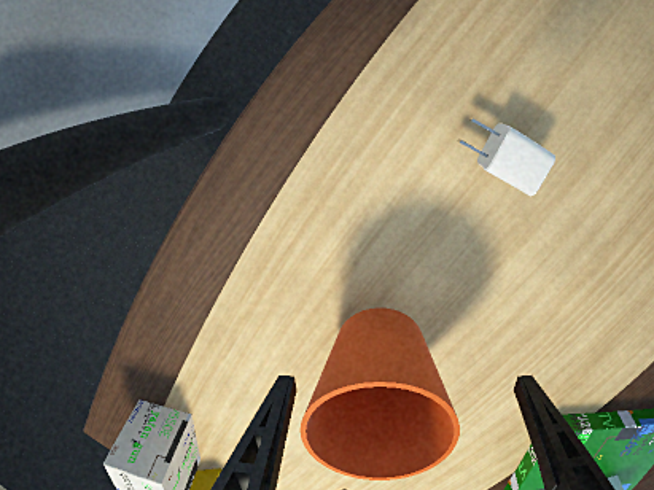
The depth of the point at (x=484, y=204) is 209 mm.
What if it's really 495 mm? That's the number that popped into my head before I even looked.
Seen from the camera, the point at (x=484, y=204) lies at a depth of 209 mm.
